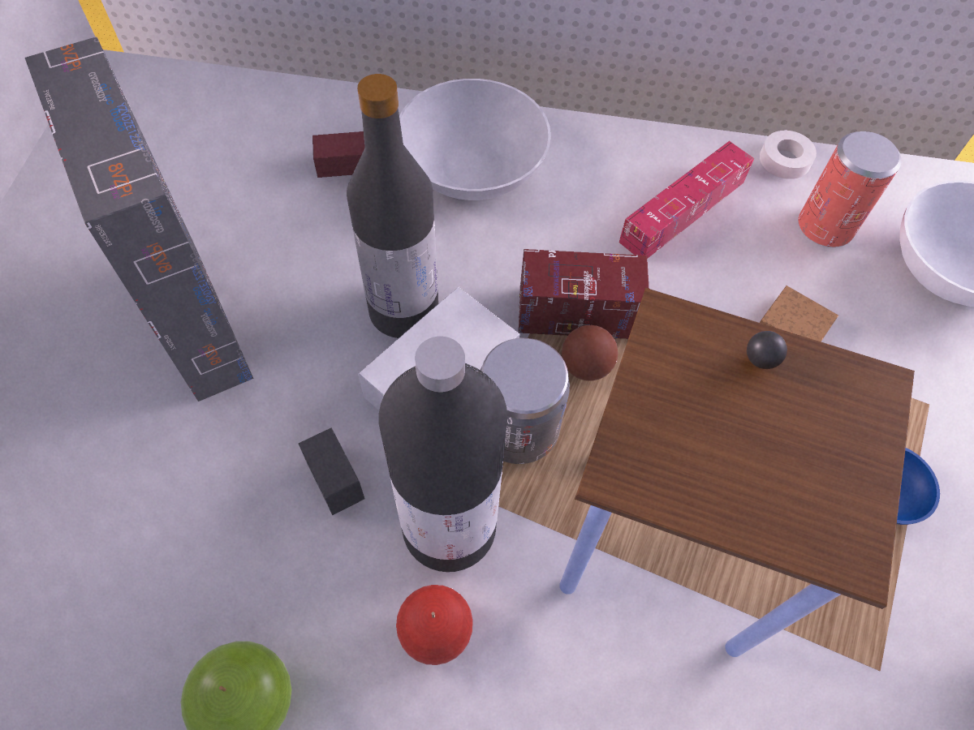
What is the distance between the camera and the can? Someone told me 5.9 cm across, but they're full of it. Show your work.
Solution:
Physical size ≈ 6.4 cm
Opposite edges: (822, 172), (873, 205)
Apparent size = √((873 - 822)² + (205 - 172)²) = 61 px
Focal length ≈ 800 px
Depth = focal length × physical size / apparent size = 800 × 6.4 / 61 = 83.9 cm
